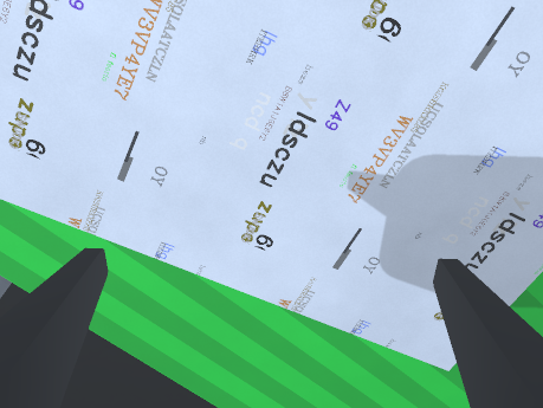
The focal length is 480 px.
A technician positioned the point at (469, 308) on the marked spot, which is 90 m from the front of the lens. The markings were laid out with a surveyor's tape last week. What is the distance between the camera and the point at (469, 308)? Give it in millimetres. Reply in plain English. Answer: That 90 m doesn't fit this picture. I'd estimate 90 mm.
